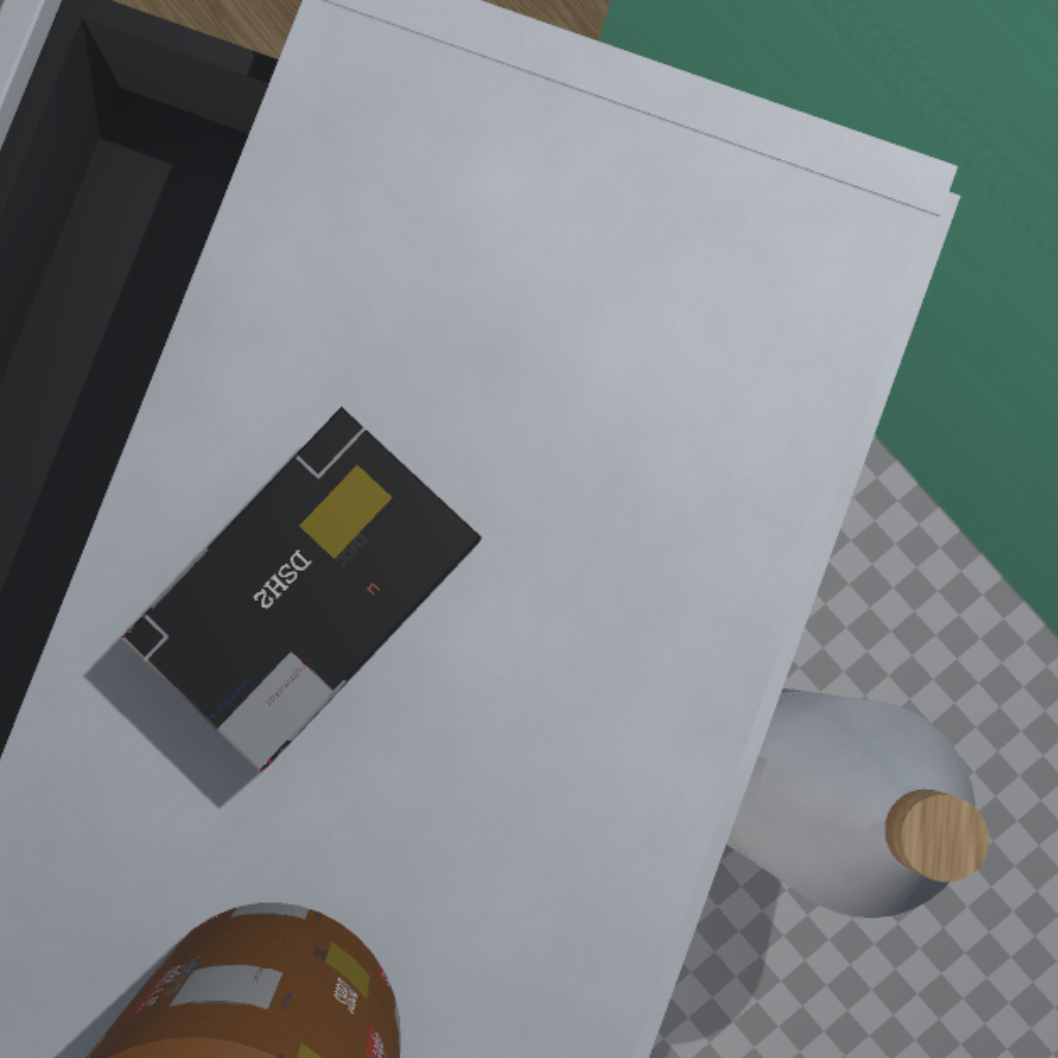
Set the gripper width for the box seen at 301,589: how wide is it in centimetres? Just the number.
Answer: 5
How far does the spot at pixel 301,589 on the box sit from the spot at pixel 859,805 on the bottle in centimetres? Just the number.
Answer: 26
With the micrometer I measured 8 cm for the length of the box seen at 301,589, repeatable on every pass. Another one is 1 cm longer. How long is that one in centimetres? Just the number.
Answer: 9
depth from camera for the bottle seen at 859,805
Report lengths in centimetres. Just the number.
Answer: 47
